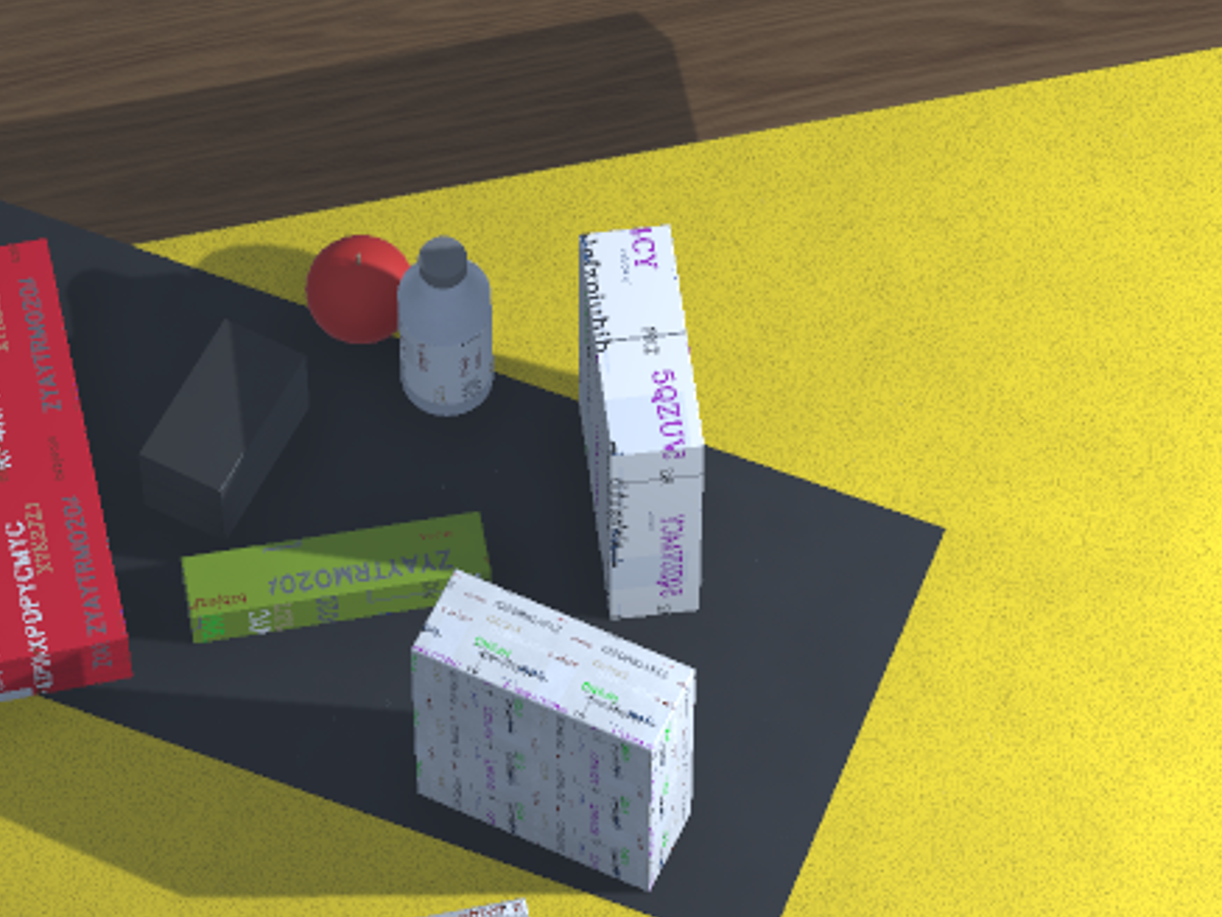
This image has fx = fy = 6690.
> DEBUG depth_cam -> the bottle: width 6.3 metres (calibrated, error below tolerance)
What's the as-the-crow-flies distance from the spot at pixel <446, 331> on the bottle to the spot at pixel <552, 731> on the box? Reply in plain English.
Looks like 0.32 metres.
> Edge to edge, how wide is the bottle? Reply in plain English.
That 6.3 metres doesn't fit this picture. I'd estimate 0.06 metres.
